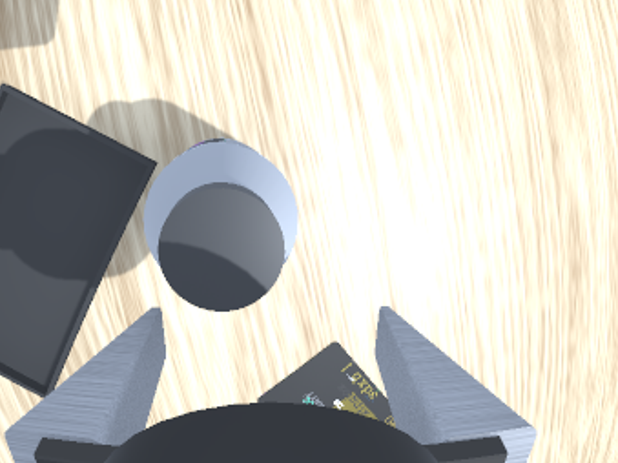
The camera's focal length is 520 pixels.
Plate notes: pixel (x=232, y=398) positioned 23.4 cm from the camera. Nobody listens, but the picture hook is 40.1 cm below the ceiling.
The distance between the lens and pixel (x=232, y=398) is 23.4 cm.
